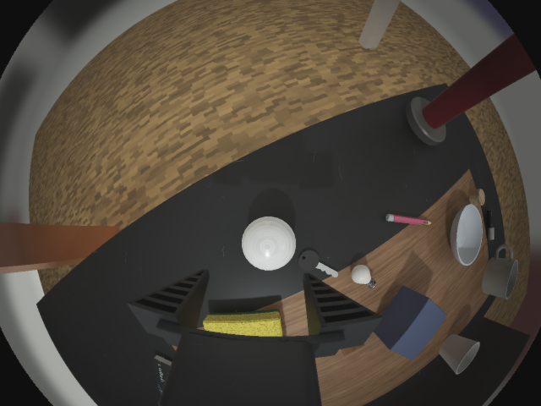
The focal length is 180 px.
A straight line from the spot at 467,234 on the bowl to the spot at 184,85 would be 1913 millimetres long.
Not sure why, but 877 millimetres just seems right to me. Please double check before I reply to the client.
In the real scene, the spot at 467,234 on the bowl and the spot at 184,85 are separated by 1913 millimetres, point to point.
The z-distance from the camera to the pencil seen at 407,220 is 205 millimetres.
